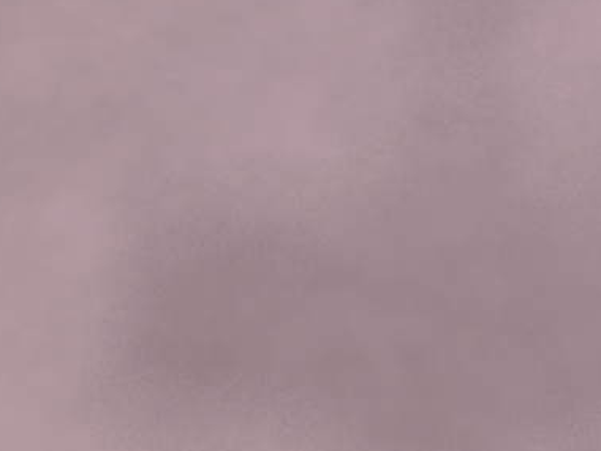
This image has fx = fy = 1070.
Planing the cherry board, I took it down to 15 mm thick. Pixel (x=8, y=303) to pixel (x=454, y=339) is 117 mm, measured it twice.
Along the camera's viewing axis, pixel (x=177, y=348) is 269 mm out.
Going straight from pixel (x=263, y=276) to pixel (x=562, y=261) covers 77 mm.
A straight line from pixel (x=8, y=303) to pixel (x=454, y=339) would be 117 mm long.
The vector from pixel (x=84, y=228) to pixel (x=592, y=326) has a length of 137 mm.
